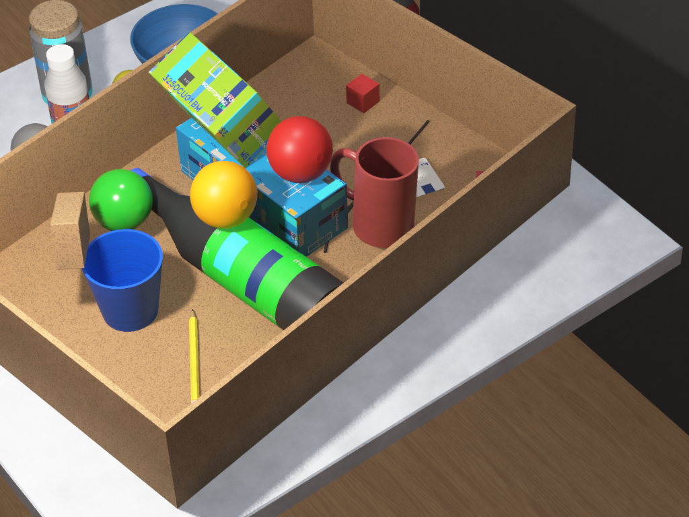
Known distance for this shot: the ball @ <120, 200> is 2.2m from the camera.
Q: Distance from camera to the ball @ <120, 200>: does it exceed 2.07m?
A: Yes.
